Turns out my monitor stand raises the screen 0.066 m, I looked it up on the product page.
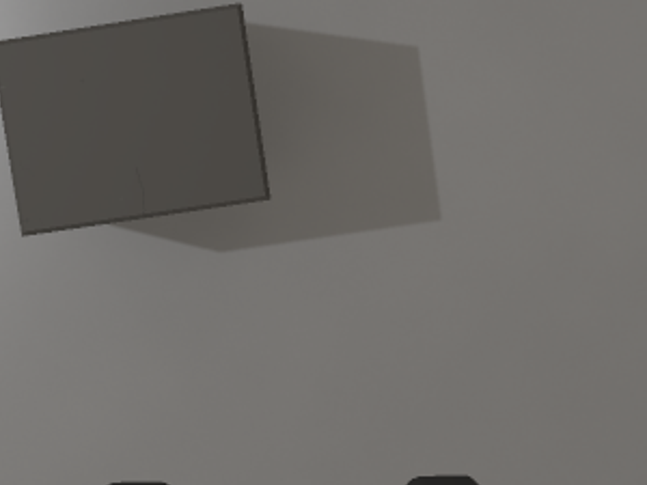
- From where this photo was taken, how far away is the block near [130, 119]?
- 0.17 m
